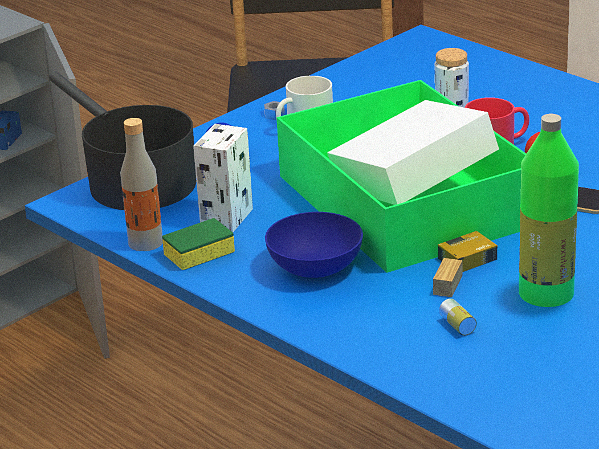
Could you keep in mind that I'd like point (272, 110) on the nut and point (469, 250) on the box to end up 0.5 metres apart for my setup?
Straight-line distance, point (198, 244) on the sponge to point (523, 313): 0.6 metres.
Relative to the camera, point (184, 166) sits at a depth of 3 metres.
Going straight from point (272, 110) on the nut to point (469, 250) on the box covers 0.7 metres.
